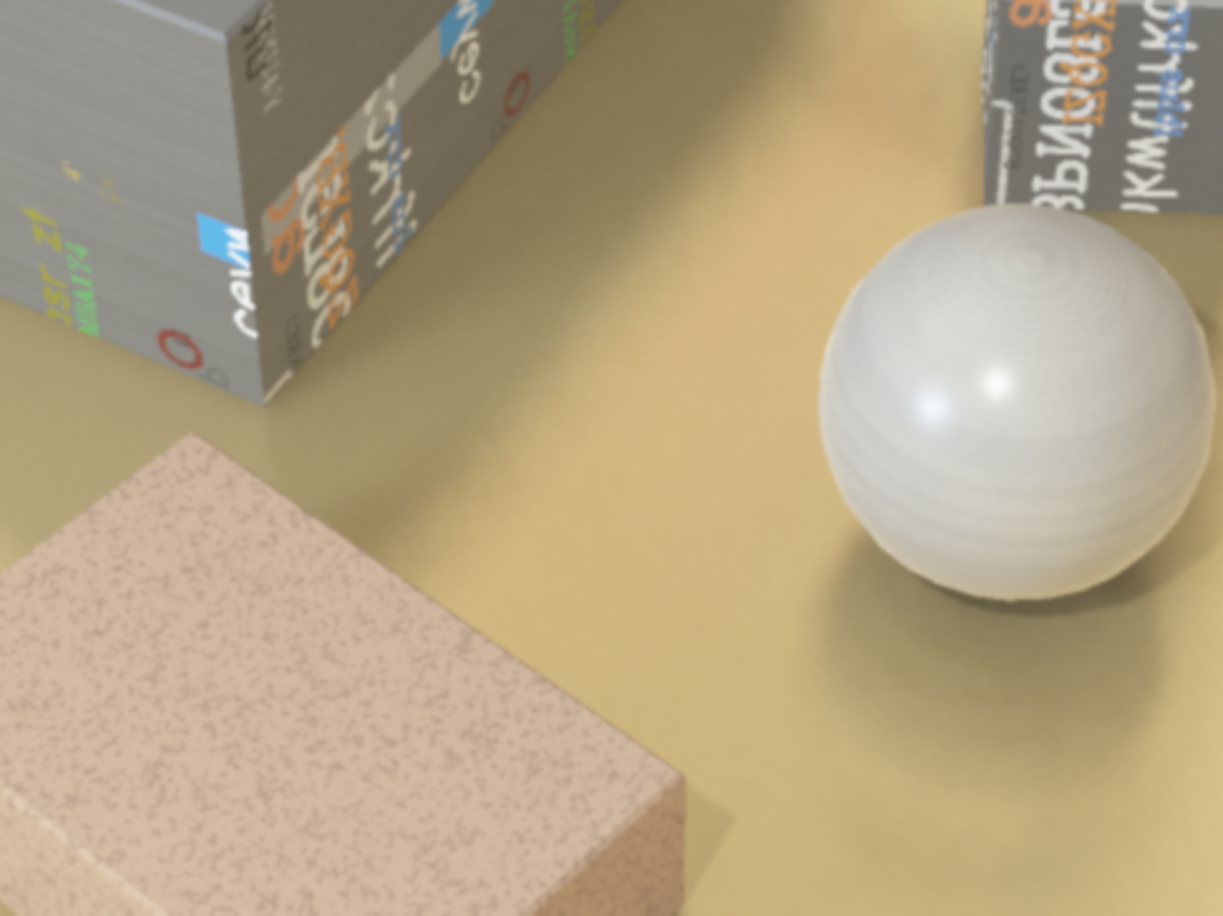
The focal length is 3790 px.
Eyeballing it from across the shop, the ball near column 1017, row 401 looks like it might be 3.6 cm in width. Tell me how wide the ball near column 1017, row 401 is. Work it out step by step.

Distance ~ 53.3 cm
Endpoints: (821, 401), (1214, 401)
Apparent size = 1214 - 821 = 393 px
Physical size = distance * apparent size / focal length = 53.3 * 393 / 3790 = 5.5 cm
